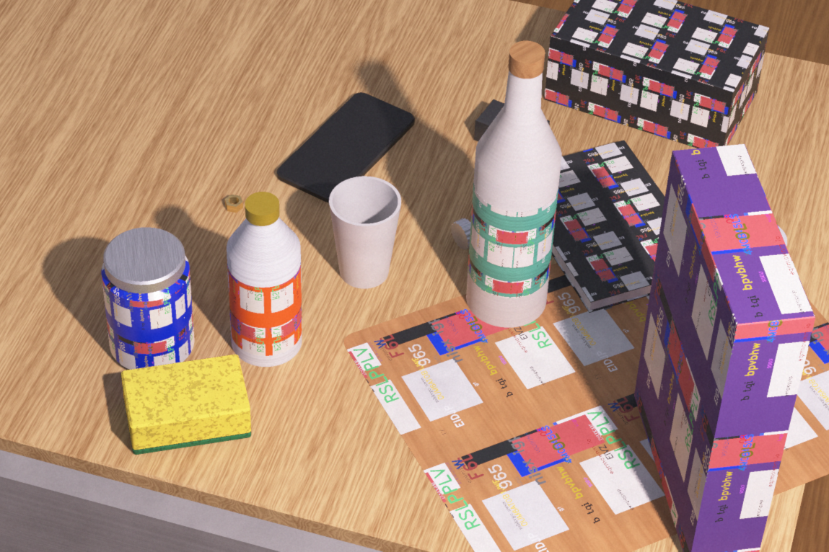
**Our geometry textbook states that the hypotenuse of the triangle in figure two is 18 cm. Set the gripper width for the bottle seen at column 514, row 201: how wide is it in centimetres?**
7 cm

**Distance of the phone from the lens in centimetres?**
212 cm

